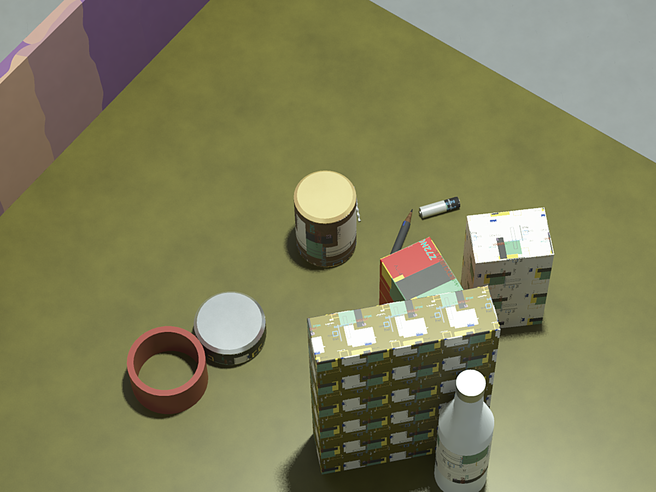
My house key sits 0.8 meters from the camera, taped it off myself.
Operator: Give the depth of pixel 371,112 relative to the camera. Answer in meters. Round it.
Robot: The z-distance from the camera to pixel 371,112 is 2.3 meters.
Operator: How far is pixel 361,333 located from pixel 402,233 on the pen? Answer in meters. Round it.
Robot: The vector from pixel 402,233 on the pen to pixel 361,333 has a length of 0.4 meters.
